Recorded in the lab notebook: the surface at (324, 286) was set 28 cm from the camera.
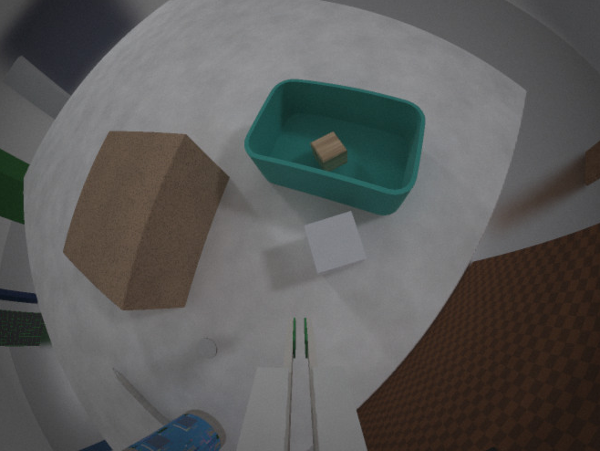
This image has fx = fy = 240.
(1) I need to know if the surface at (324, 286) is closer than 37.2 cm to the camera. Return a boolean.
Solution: true
